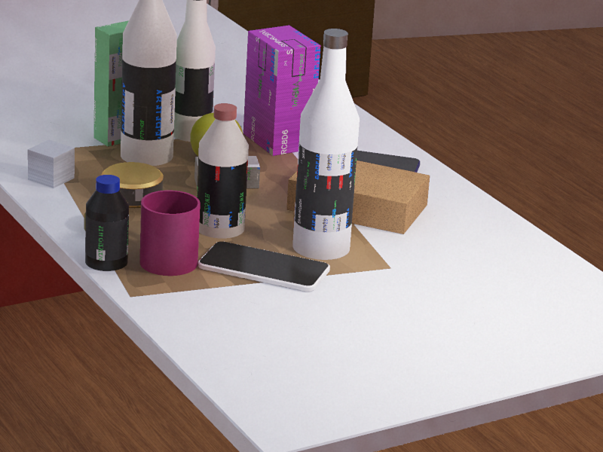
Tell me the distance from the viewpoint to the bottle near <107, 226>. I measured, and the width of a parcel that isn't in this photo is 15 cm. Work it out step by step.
True span ~ 5.4 cm
Endpoints: (85, 222), (128, 222)
Span in pixels = 128 - 85 = 43 px
Focal length ~ 1970 px
Depth = focal length * true span / span in pixels = 1970 * 5.4 / 43 = 247.4 cm
